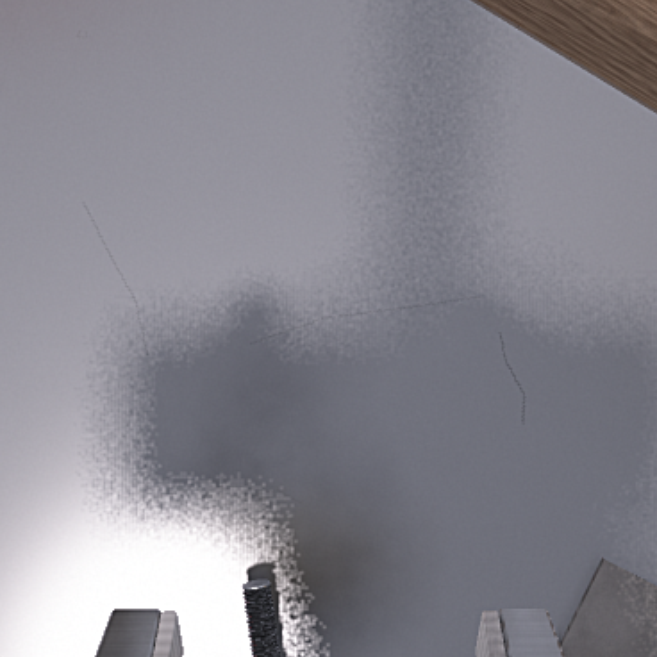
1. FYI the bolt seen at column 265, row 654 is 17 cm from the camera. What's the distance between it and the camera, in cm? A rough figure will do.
17
